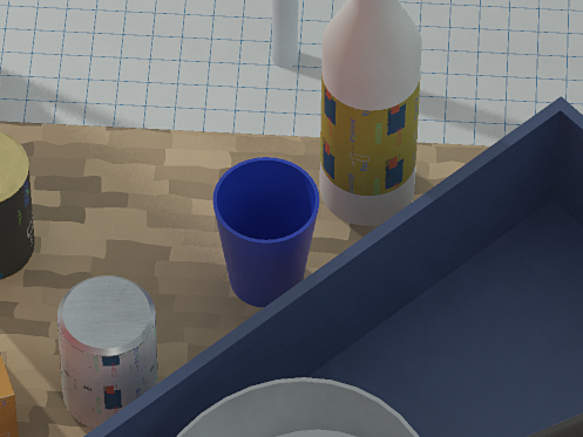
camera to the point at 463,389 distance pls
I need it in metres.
3.26
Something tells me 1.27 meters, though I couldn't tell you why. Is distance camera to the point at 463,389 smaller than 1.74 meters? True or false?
False
